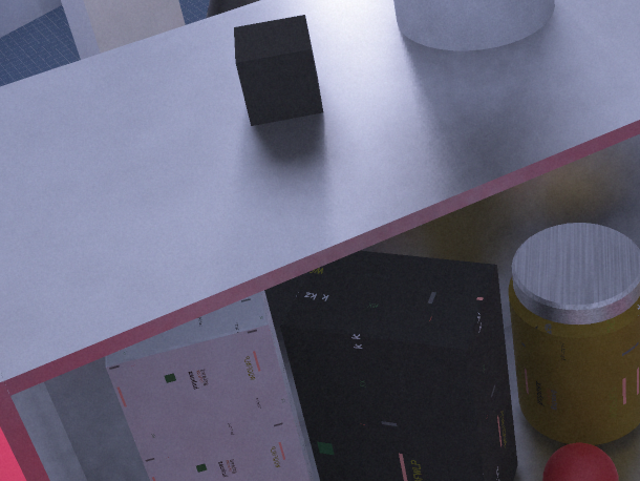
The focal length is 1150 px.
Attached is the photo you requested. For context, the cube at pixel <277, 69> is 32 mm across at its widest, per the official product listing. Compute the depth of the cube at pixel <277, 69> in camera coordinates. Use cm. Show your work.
True size: about 3.2 cm, as given
Edge pixels: (239, 77), (314, 63)
Size in the image = sqrt((314 - 239)^2 + (77 - 63)^2) = 76 px
Distance = focal length * true size / size in the image = 1150 * 3.2 / 76 = 48.4 cm
